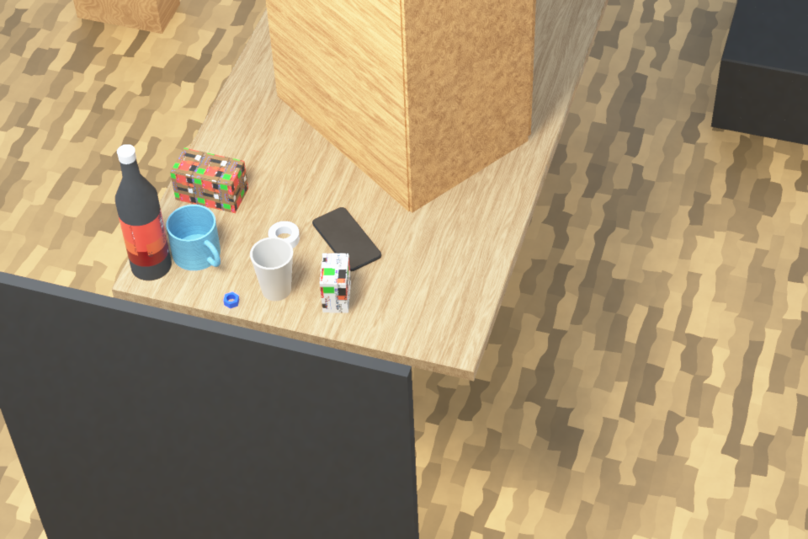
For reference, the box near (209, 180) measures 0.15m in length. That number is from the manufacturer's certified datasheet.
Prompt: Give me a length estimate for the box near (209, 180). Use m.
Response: 0.15m.

